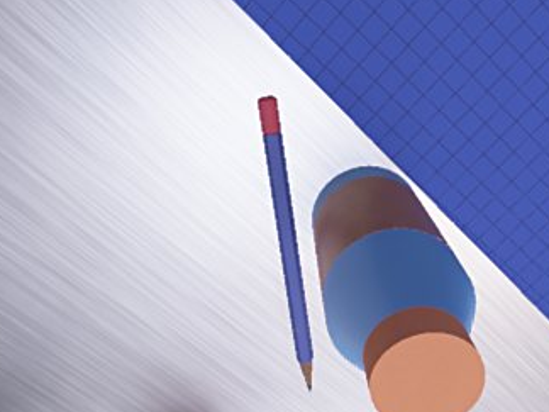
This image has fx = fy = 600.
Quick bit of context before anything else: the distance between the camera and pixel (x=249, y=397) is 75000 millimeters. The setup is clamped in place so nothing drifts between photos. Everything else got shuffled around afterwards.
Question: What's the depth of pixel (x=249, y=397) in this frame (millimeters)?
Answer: It looks closer to 287 millimeters, so I'd double-check that 75000 millimeters.

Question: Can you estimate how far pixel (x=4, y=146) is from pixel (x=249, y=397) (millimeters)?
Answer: 154 millimeters

